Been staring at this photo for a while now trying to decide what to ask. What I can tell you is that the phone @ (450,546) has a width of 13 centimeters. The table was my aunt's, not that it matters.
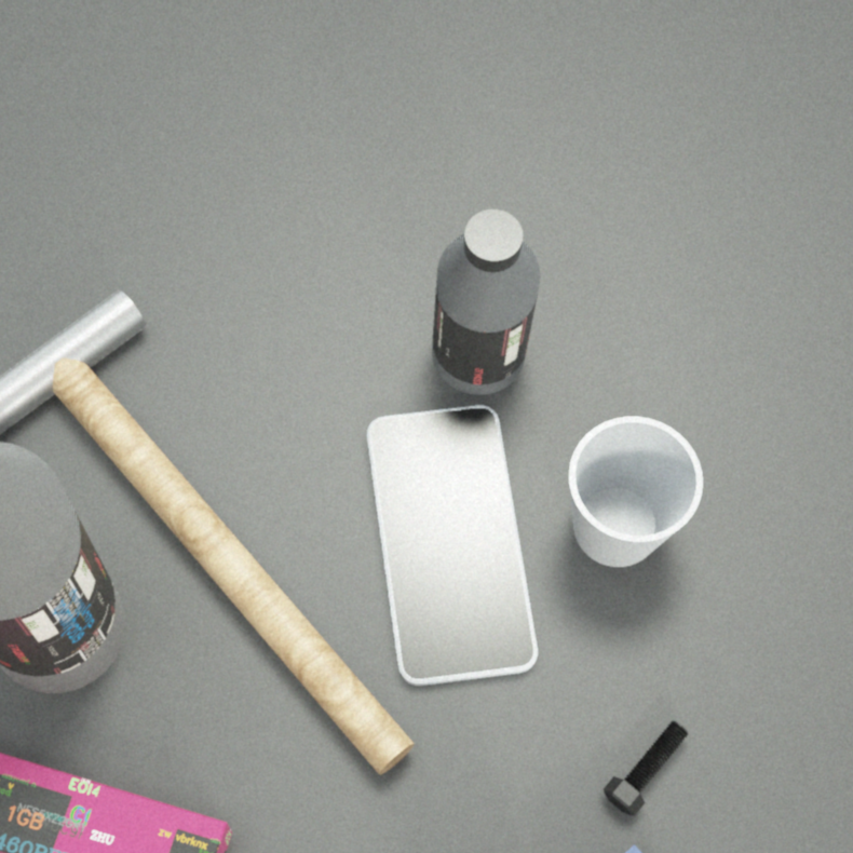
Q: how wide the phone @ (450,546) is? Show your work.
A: True size ≈ 13.0 cm, as given
So the width is 13.0 cm.
